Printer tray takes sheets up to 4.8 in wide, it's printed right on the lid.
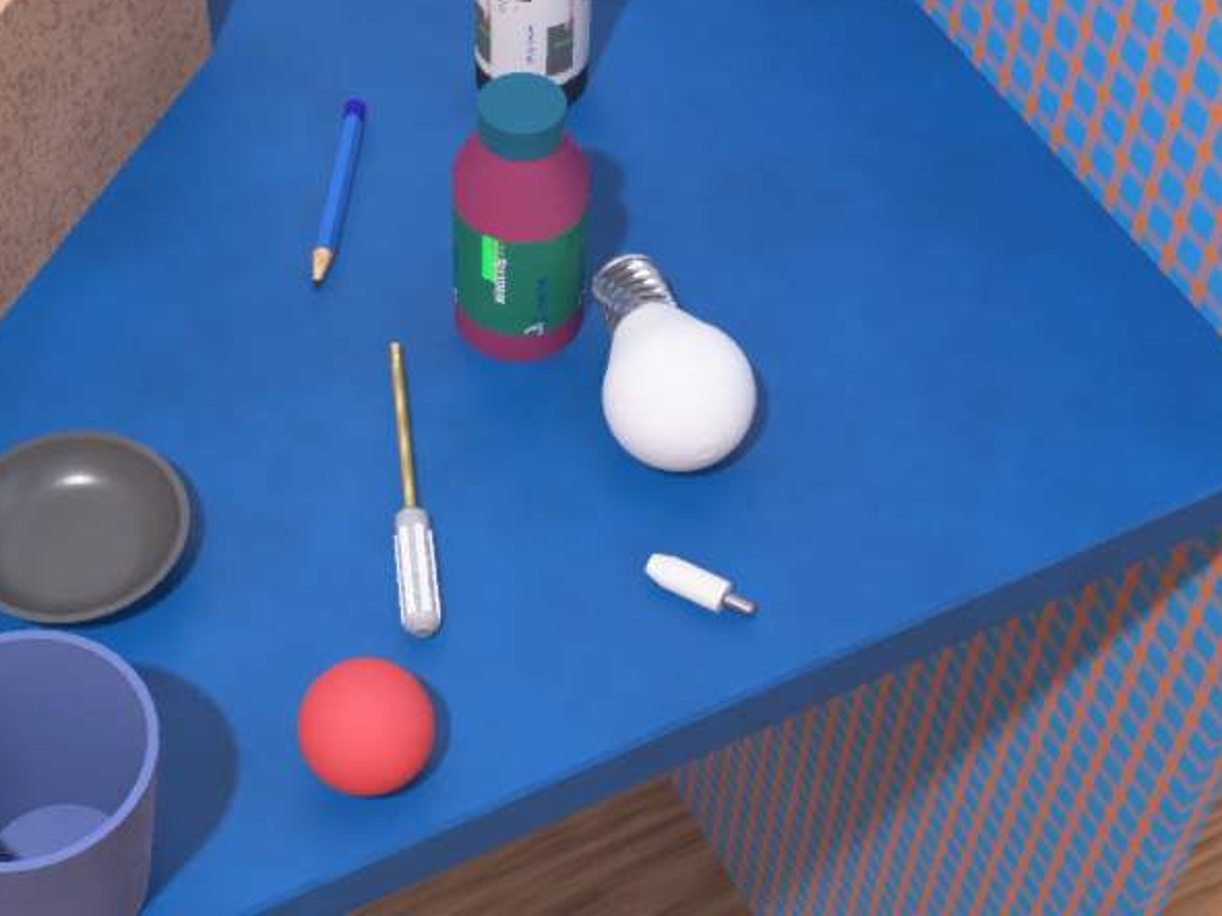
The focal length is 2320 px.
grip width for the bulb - 1.8 in
